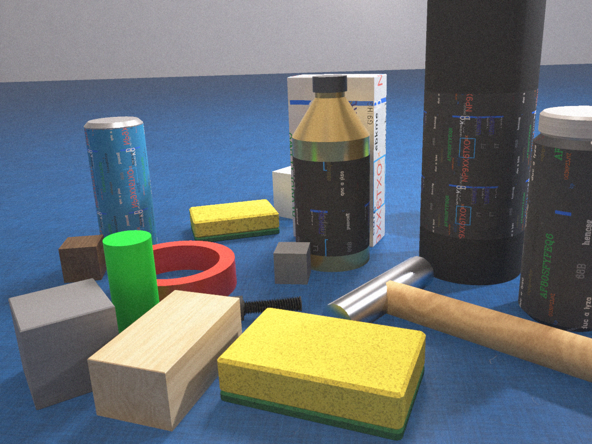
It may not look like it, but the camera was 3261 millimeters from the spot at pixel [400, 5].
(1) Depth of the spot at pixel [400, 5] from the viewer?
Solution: 3261 millimeters
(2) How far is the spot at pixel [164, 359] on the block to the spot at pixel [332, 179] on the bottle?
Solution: 228 millimeters
